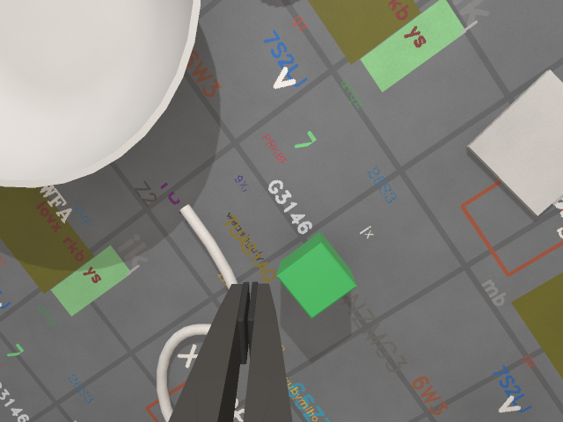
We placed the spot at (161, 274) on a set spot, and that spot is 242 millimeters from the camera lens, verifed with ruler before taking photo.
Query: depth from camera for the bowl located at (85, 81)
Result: 222 millimeters.
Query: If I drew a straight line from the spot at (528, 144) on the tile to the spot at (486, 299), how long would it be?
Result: 98 millimeters.
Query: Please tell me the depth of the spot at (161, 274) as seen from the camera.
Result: 242 millimeters.
